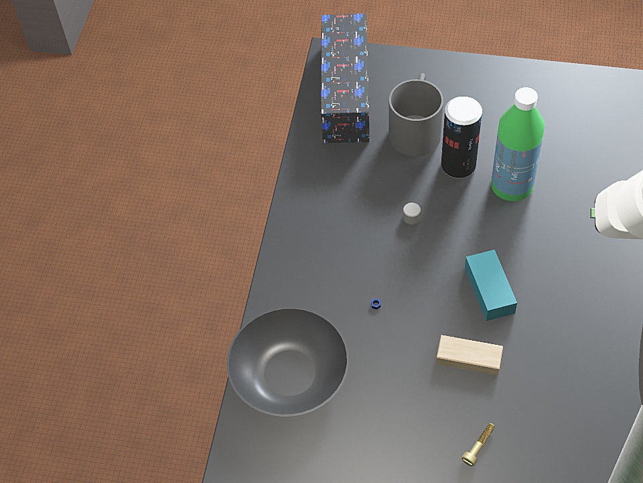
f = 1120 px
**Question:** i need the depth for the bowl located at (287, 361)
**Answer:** I'd say 5 ft.

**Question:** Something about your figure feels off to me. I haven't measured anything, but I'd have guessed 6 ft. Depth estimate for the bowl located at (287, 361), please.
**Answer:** About 5 ft from the camera.

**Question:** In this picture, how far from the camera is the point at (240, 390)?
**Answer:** Looks like 5 ft.

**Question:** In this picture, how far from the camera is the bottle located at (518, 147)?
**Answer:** It's roughly 5 ft from the lens.

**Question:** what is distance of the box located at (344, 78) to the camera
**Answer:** Maybe 6 ft.

